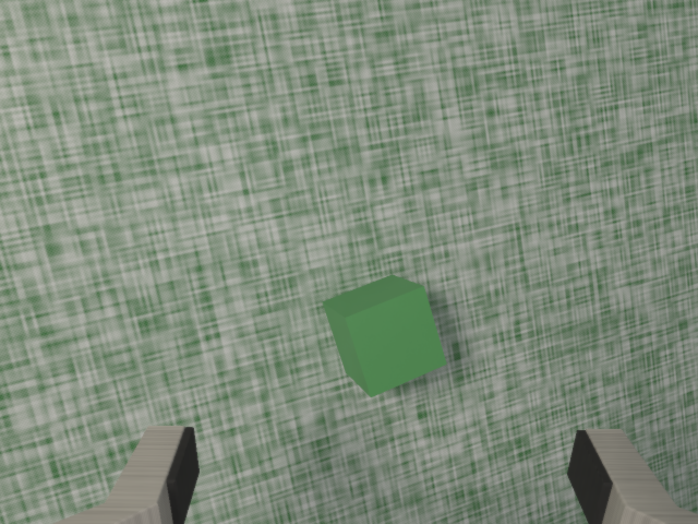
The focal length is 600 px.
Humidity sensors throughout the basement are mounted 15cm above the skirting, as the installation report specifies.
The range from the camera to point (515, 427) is 26cm.
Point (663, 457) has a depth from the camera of 29cm.
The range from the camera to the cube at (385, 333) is 20cm.
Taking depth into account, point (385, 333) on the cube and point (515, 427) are 9cm apart.
